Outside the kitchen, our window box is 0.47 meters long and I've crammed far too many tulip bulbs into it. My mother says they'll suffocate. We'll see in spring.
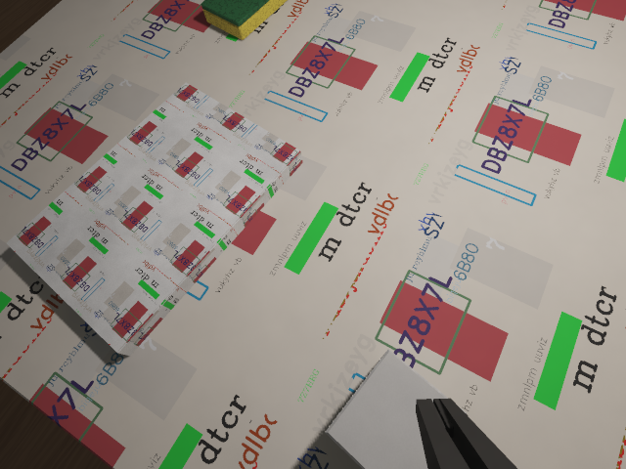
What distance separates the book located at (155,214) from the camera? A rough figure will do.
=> The depth of the book located at (155,214) is 0.35 meters.
